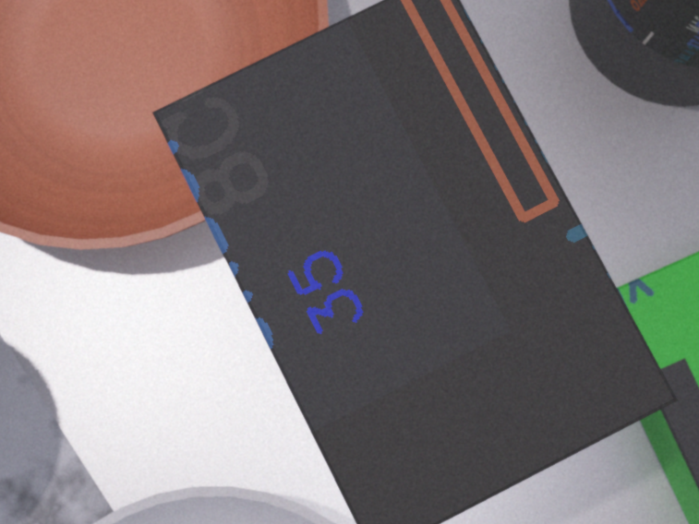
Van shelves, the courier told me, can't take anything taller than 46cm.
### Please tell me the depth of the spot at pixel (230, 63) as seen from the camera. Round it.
about 36cm

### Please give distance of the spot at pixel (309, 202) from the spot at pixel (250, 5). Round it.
about 18cm

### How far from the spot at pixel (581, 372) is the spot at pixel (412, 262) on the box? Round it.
about 4cm

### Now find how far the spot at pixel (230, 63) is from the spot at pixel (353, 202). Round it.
about 18cm

